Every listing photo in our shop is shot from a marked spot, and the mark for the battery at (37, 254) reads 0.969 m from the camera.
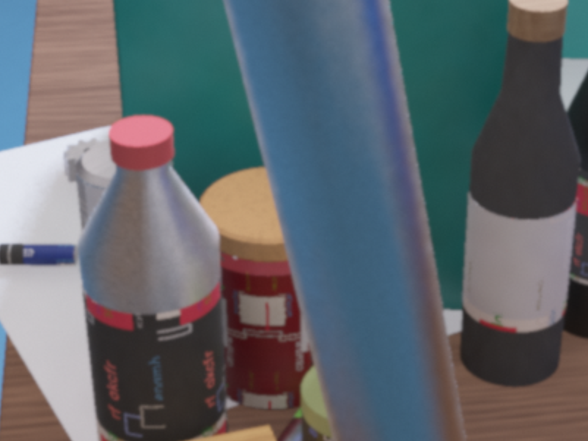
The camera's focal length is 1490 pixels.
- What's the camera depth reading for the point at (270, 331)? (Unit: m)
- Approximately 0.812 m.
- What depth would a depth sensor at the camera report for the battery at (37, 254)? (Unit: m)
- 0.969 m.
